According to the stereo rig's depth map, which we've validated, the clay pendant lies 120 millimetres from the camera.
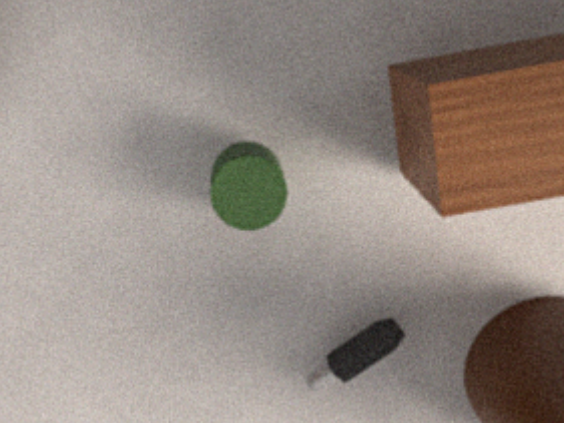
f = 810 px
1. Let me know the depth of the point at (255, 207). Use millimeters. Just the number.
313
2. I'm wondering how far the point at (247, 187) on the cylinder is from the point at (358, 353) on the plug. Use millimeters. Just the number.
93
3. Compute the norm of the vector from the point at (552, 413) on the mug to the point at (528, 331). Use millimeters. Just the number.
54
